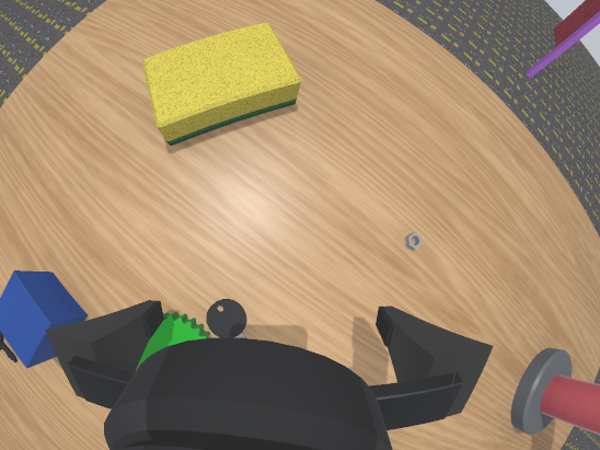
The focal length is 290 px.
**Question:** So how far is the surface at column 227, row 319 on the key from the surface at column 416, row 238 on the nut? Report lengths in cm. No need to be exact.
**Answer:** 13 centimeters.

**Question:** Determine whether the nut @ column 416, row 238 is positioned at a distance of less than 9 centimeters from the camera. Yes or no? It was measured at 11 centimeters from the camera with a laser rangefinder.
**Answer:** No.

